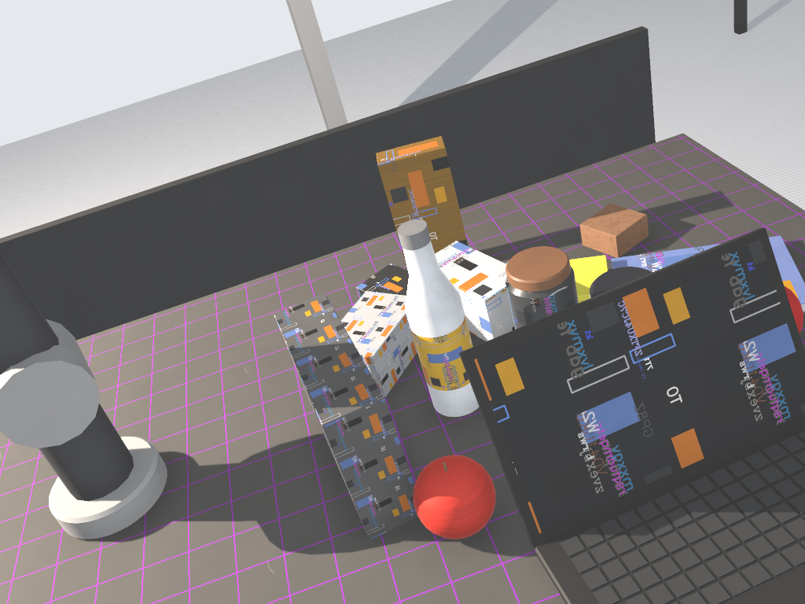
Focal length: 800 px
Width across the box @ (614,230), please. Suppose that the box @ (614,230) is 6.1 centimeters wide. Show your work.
Real size = 6.1 cm (your figure)
Answer: 6.1 cm
